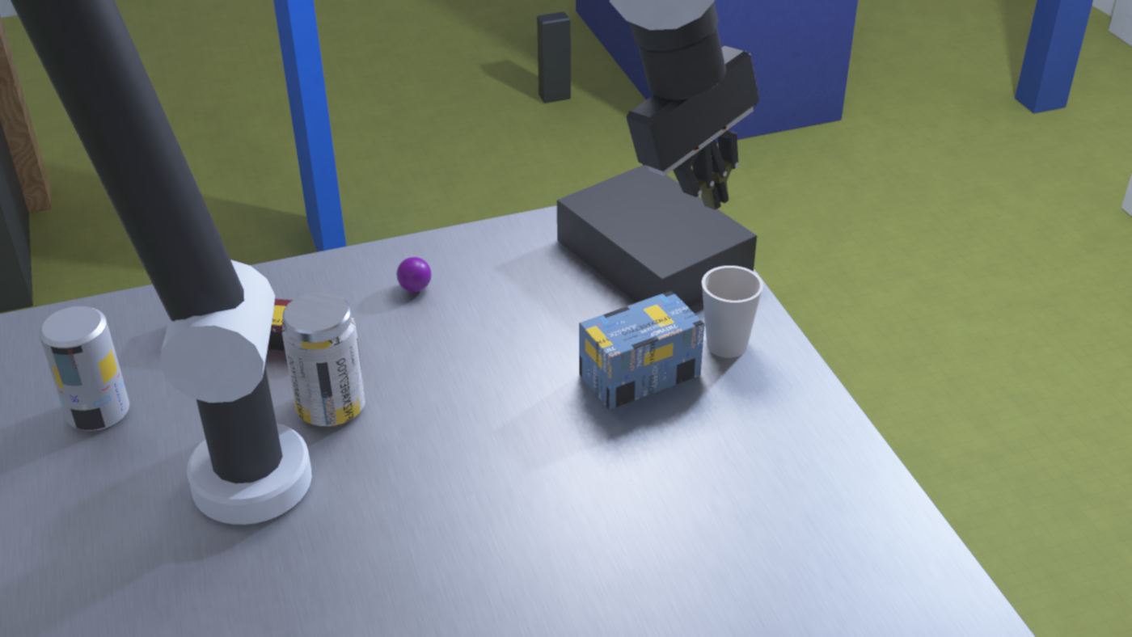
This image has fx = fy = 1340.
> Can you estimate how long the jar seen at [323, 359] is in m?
0.14 meters
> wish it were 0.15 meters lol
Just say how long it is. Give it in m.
0.14 meters
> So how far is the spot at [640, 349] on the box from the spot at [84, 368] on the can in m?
0.57 meters
